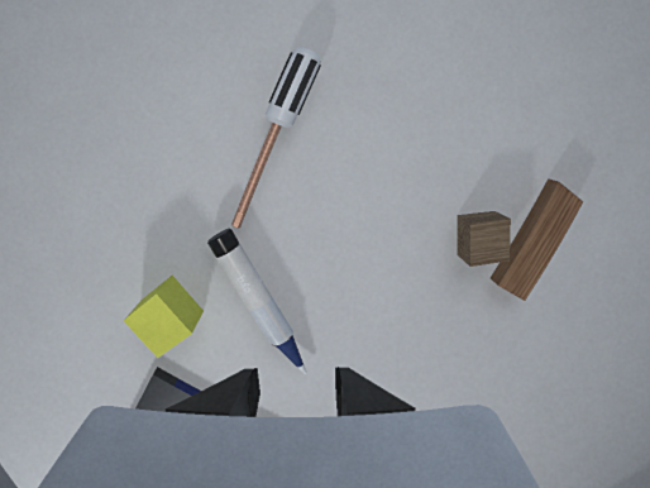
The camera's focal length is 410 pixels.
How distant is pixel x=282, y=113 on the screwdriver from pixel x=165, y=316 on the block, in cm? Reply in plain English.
I'd say 14.5 cm.

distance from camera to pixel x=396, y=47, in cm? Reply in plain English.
Somewhere near 23.3 cm.

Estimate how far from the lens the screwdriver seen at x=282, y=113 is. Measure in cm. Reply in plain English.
Depth: 22.5 cm.

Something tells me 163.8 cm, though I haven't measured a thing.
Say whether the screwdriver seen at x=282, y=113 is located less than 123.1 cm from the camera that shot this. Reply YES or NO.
YES

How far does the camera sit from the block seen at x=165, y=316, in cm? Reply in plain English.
It's 24.1 cm away.

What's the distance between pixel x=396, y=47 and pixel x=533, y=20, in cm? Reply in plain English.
It comes to 10.6 cm.

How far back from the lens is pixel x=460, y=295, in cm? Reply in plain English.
Estimated at 28.4 cm.

